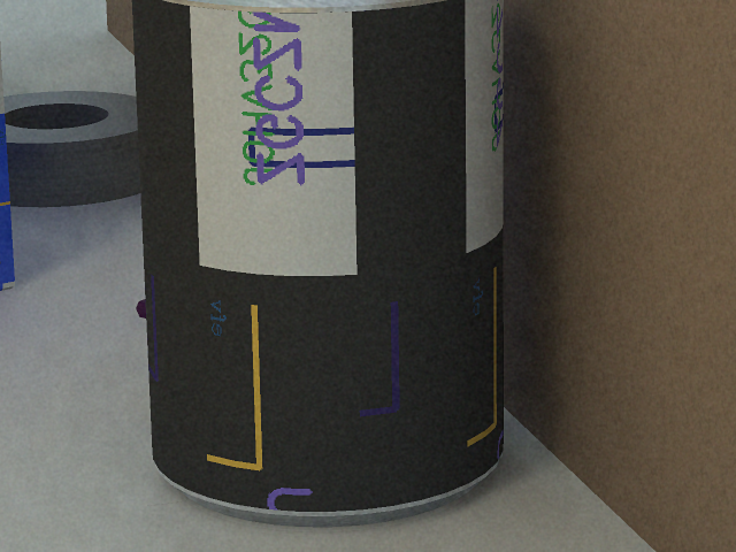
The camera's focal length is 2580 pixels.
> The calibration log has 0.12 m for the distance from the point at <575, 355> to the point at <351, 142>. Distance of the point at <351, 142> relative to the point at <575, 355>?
0.12 m
